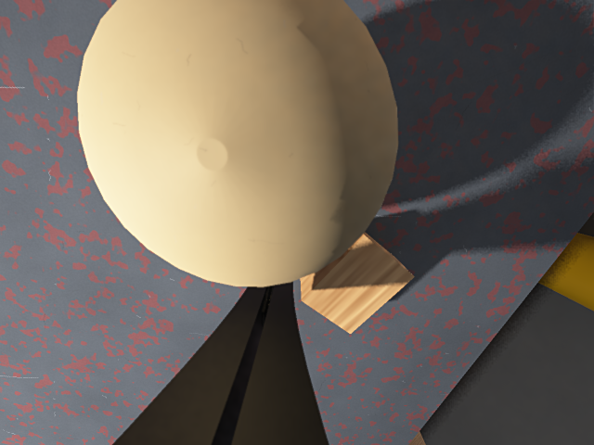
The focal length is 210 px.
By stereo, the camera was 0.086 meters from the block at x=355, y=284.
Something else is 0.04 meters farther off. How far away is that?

0.126 meters.

